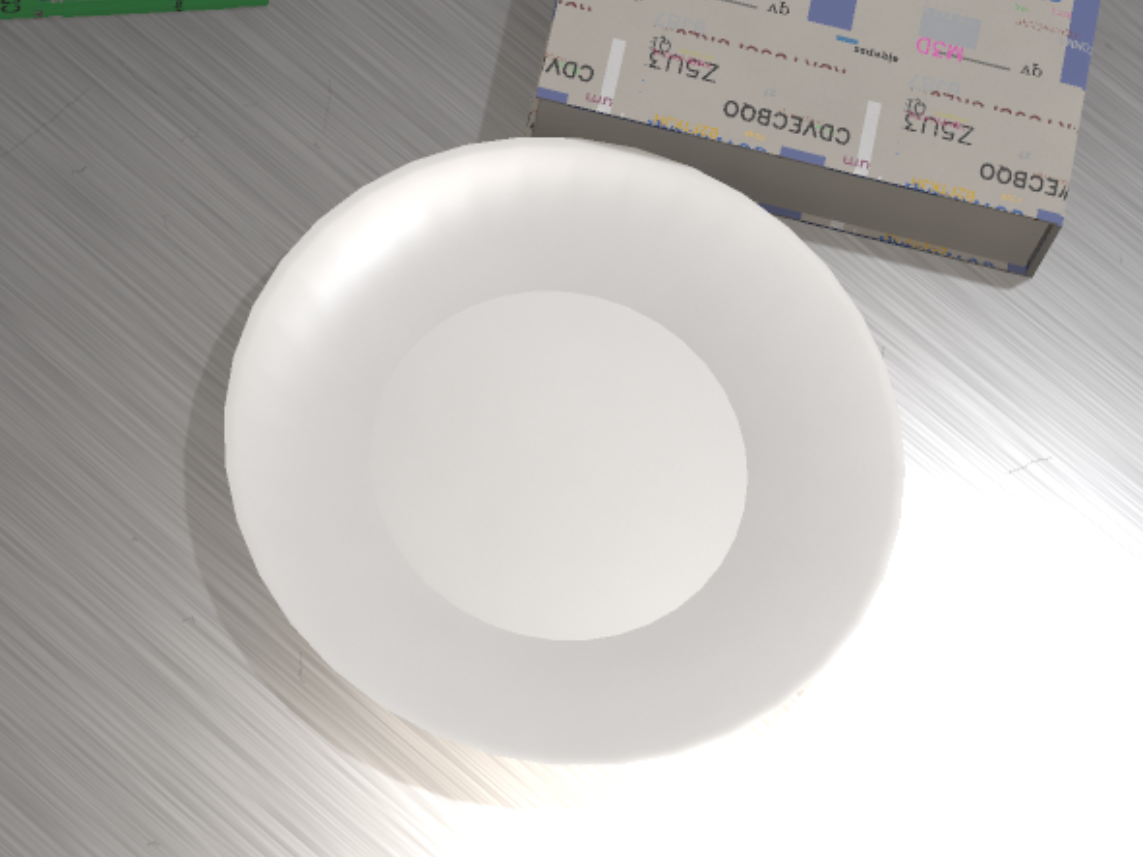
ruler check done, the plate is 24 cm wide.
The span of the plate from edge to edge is 24 cm.
